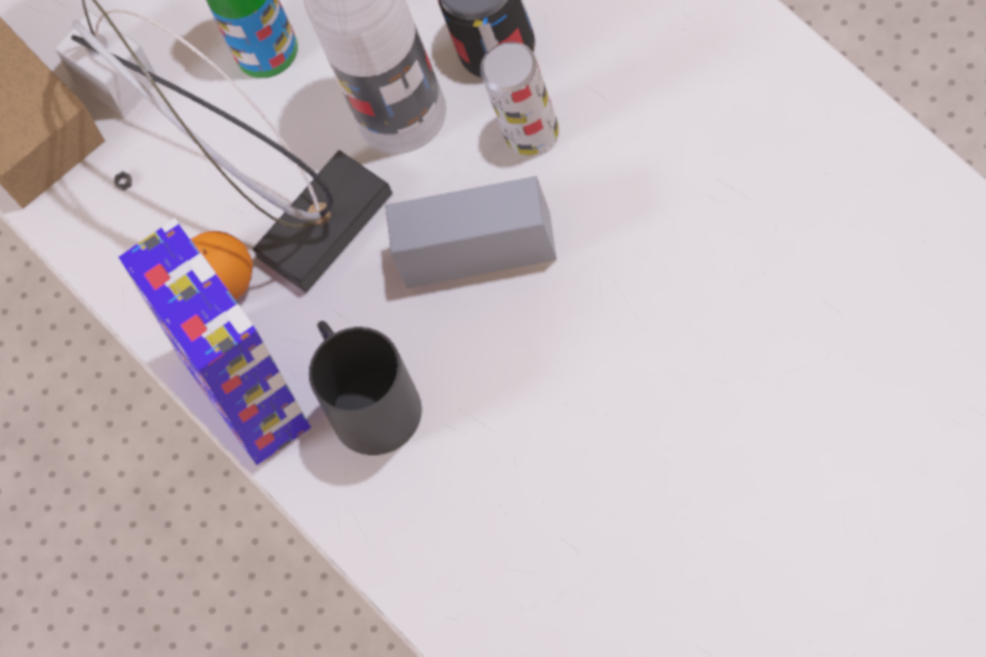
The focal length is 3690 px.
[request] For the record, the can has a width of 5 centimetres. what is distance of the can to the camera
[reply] about 338 centimetres
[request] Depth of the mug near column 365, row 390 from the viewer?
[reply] about 341 centimetres
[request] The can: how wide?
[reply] 5 centimetres
